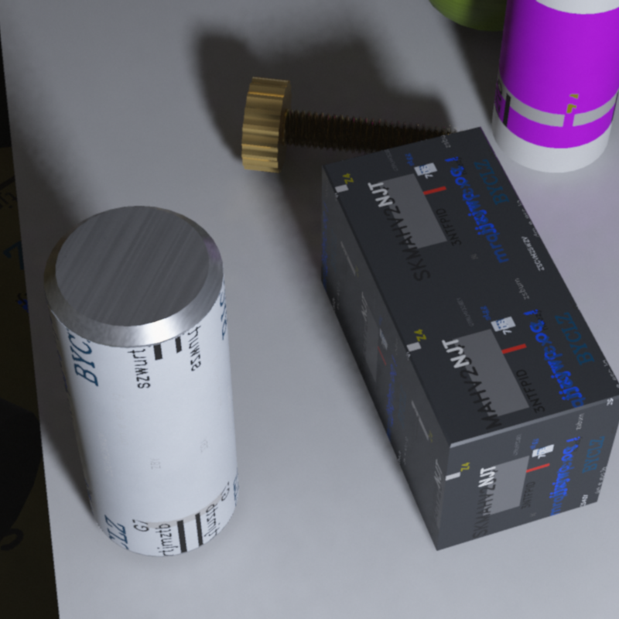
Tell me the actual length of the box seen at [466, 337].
145 millimeters
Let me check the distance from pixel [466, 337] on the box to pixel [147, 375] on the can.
119 millimeters
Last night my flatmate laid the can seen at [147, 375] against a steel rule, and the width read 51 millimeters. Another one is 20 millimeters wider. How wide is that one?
71 millimeters
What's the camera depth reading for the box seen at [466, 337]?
540 millimeters
